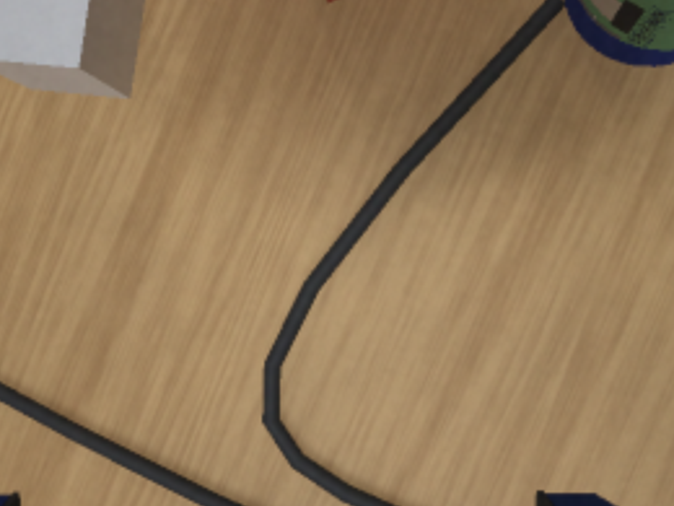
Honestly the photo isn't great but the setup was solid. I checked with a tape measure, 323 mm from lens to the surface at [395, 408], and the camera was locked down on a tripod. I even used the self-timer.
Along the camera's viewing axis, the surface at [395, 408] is 323 mm out.
